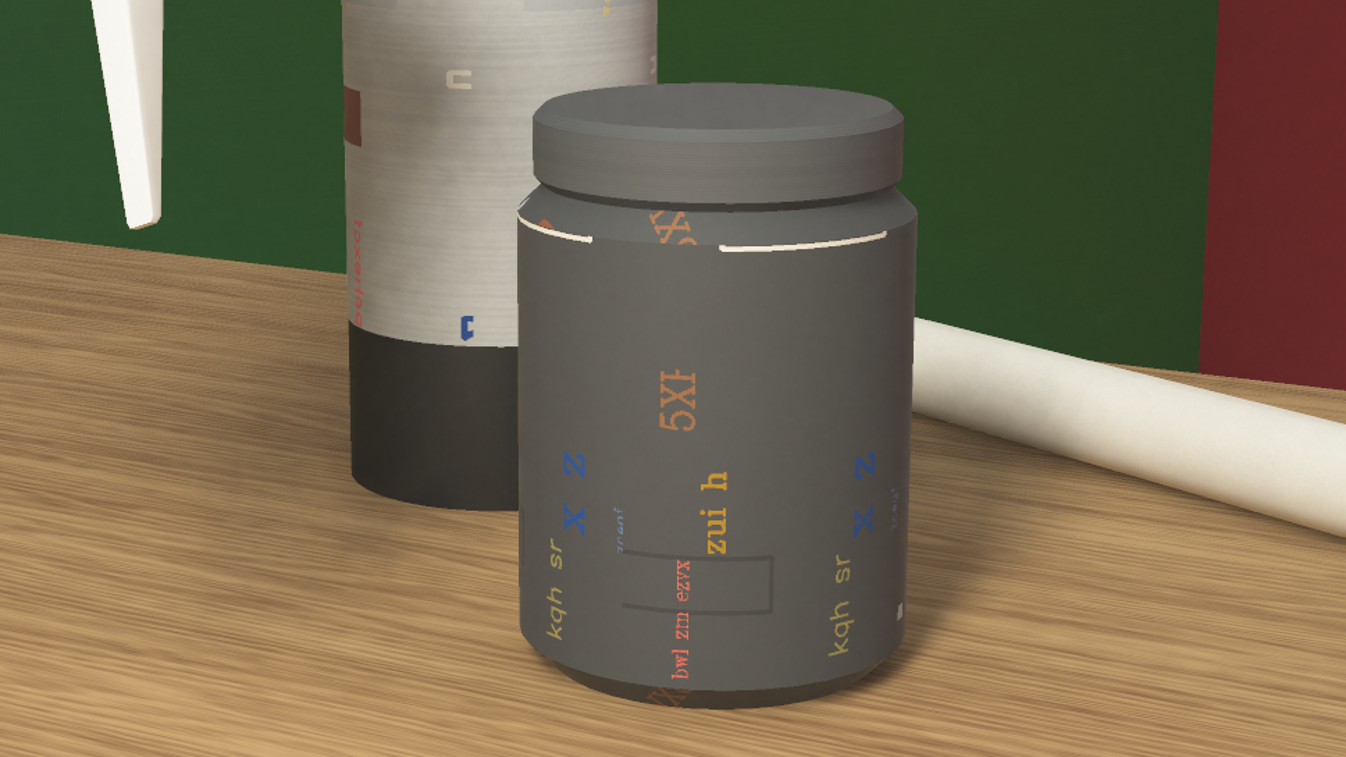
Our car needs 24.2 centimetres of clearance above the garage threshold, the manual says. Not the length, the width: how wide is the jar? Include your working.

Distance from the camera ≈ 48.7 cm
Opposite edges: (519, 396), (911, 396)
Apparent span = 911 - 519 = 392 px
Focal length ≈ 2570 px
True span = distance from the camera · apparent span / focal length = 48.7 · 392 / 2570 = 7.4 cm
